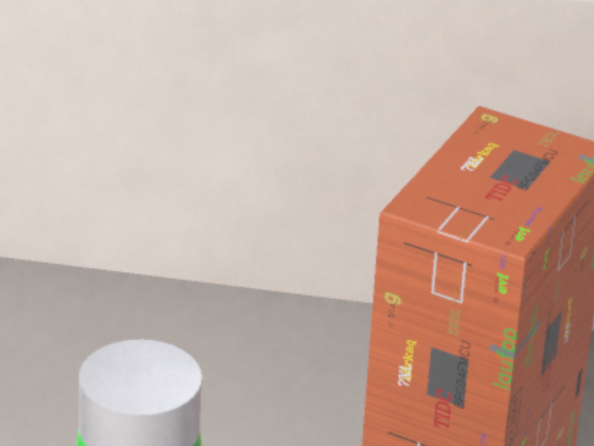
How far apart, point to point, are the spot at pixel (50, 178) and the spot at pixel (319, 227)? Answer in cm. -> ~12.4 centimeters
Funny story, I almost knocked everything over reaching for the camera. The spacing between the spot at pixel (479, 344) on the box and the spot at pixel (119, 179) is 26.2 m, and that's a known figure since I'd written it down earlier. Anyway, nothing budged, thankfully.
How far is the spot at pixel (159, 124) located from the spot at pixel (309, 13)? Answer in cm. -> Around 9.1 centimeters, point to point.
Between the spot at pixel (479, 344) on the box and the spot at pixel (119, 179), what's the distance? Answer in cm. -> About 26.2 centimeters, going by the photo. Is 26.2 m a typo?
